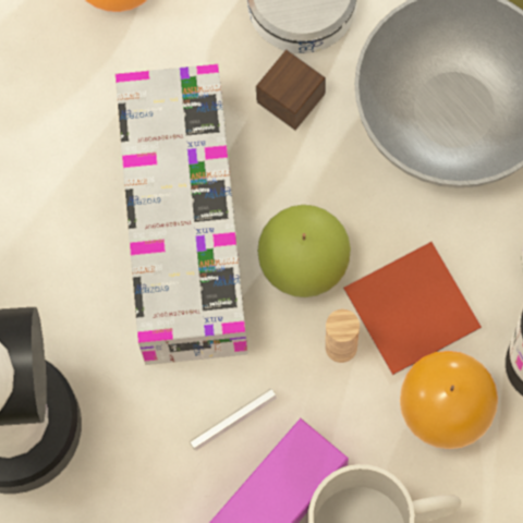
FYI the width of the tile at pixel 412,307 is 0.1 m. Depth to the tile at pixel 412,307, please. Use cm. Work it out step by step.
Real span ≈ 10.0 cm (as stated)
Edges: (368, 331), (456, 283)
Apparent span = sqrt((456 - 368)^2 + (331 - 283)^2) = 100 px
Focal length ≈ 2100 px
Distance = focal length * real span / apparent span = 2100 * 10.0 / 100 = 210.0 cm
